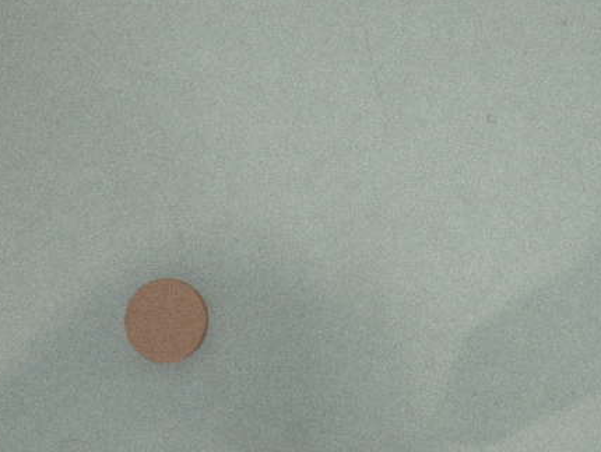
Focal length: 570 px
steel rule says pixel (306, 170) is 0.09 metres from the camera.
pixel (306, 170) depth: 0.09 metres
